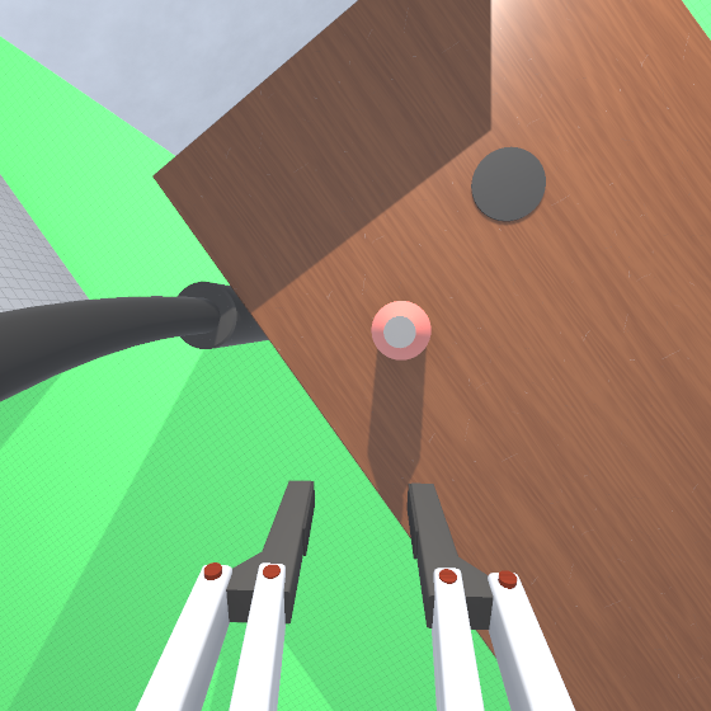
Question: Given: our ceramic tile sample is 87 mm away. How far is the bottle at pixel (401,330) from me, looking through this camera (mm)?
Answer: 428

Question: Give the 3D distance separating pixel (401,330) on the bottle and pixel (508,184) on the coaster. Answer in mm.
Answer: 270

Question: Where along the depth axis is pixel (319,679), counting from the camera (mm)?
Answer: 1625

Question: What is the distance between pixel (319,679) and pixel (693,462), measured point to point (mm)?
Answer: 1564

